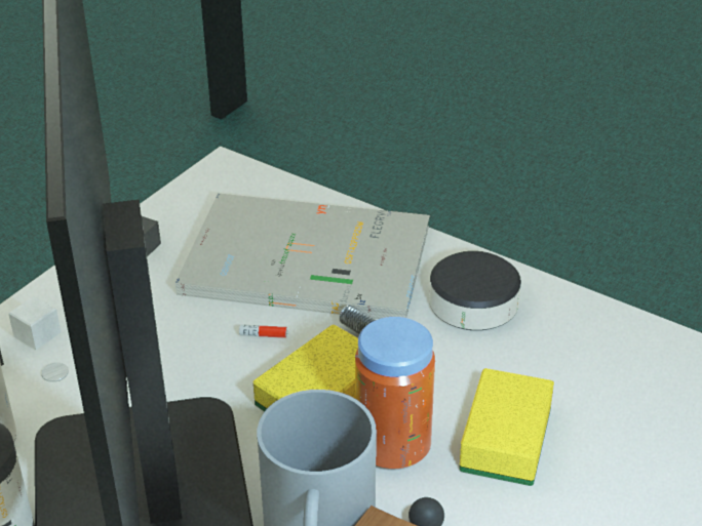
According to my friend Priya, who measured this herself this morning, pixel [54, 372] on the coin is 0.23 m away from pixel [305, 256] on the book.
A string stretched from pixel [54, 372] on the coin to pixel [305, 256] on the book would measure 0.23 m.
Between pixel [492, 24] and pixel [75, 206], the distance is 2.48 m.
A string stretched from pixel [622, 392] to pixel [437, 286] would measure 0.16 m.
